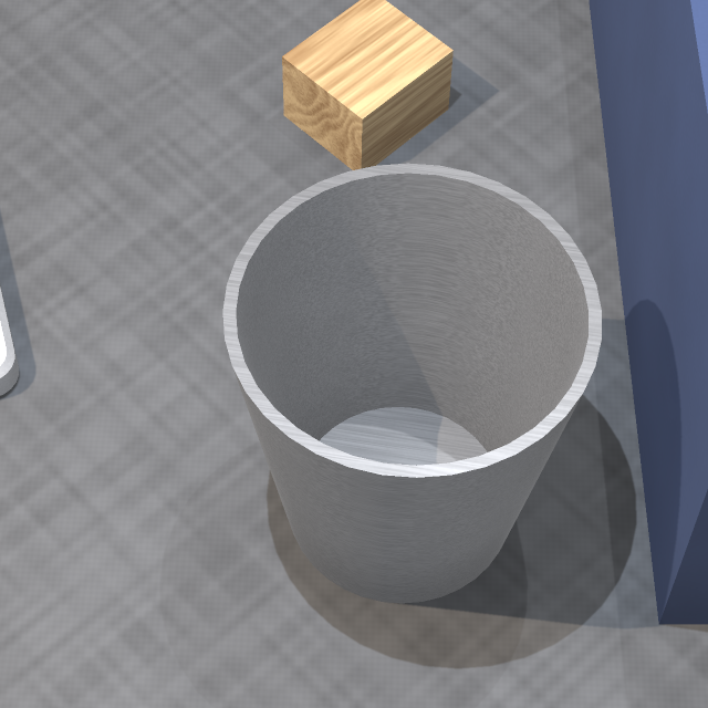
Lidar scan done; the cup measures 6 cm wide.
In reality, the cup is 6 cm wide.
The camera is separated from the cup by 35.5 cm.
